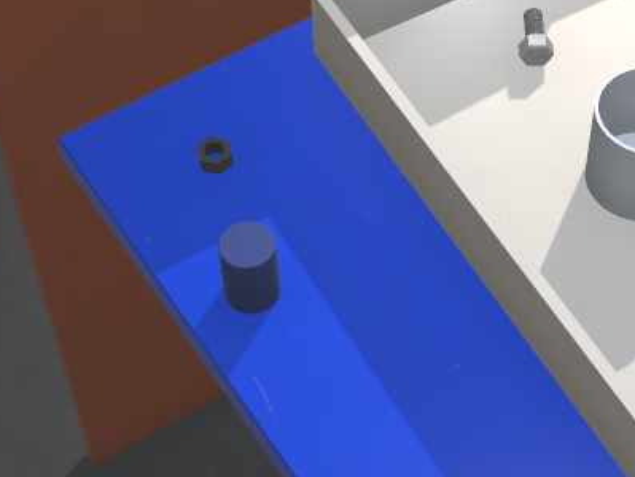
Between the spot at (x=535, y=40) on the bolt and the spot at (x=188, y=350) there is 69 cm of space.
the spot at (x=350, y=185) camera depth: 129 cm
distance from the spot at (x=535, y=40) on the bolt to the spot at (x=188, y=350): 69 cm
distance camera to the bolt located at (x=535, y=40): 133 cm
